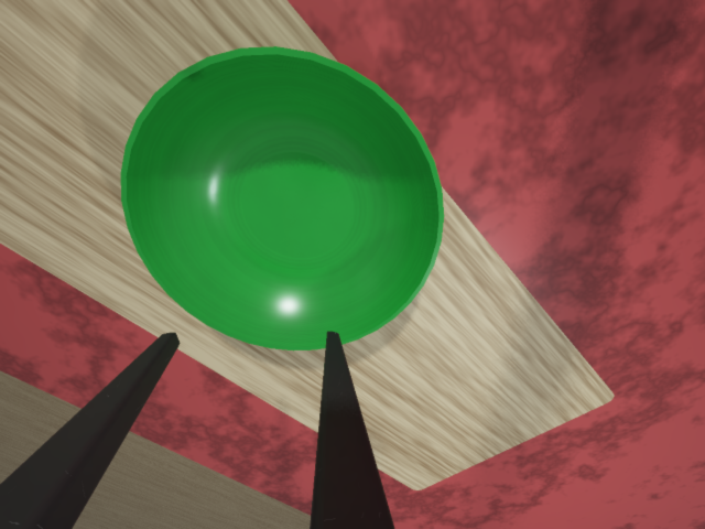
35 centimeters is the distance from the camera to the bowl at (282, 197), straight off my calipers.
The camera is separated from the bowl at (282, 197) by 35 centimeters.
